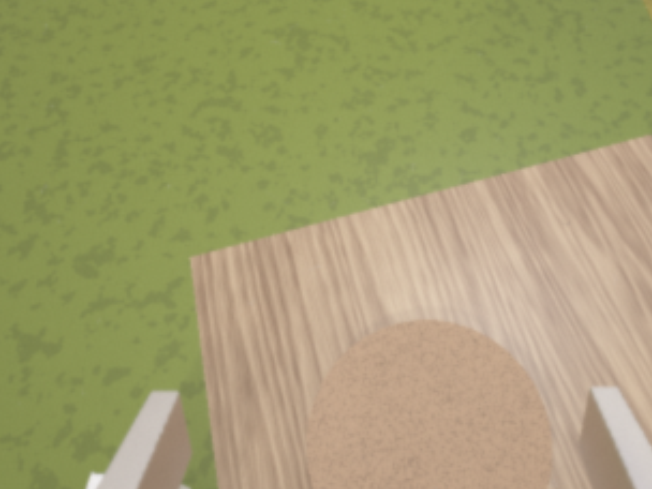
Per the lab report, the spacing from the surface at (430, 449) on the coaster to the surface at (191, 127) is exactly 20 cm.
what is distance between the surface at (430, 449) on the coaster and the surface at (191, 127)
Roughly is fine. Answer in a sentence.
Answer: It comes to 20 cm.
